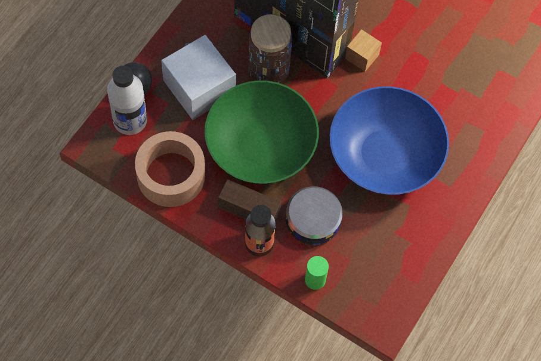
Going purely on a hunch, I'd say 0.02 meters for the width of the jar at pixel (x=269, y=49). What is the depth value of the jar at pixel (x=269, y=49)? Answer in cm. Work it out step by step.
Physical span ≈ 6.4 cm
Opposite edges: (249, 46), (290, 50)
Apparent span = sqrt((290 - 249)^2 + (50 - 46)^2) = 41 px
Focal length ≈ 1230 px
Depth = focal length * physical span / apparent span = 1230 * 6.4 / 41 = 192.0 cm
